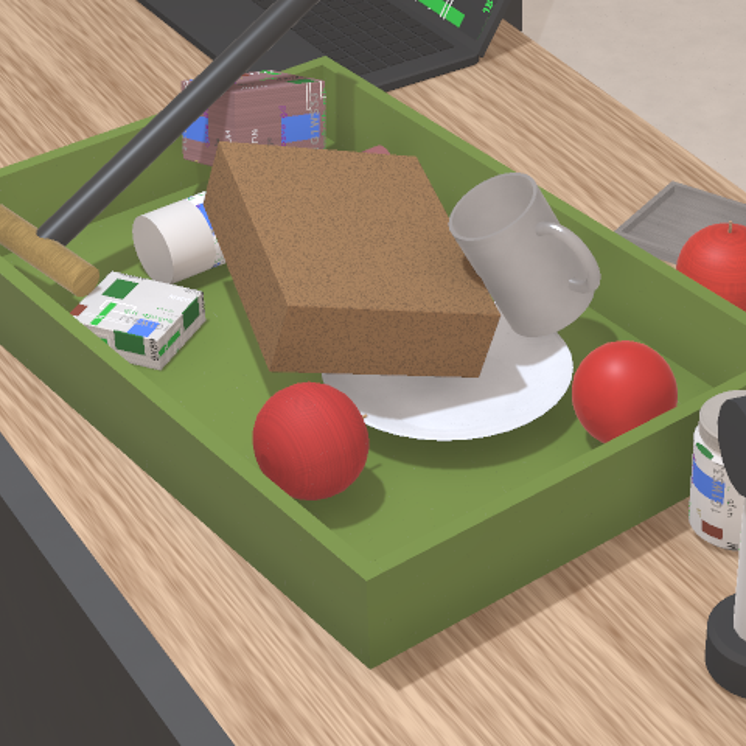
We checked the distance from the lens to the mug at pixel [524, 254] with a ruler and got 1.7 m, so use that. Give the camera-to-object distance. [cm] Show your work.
Depth: about 170.0 cm (your figure)
So the depth is 170.0 cm.
